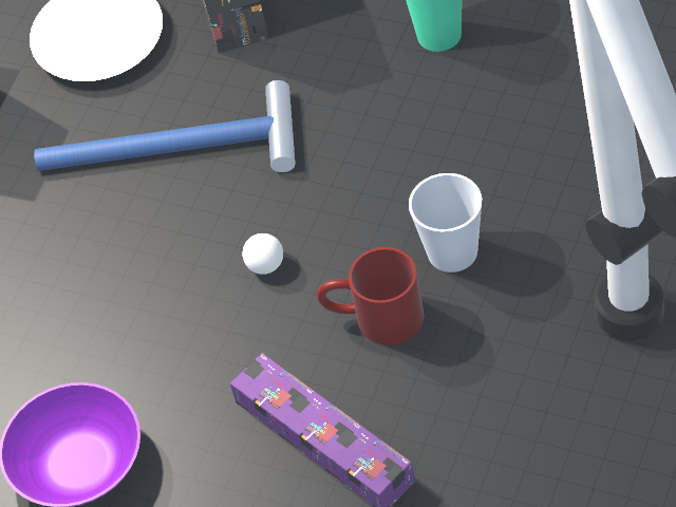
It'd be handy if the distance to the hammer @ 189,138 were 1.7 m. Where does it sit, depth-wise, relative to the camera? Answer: 2.35 m
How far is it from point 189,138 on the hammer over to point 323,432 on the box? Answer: 0.43 m
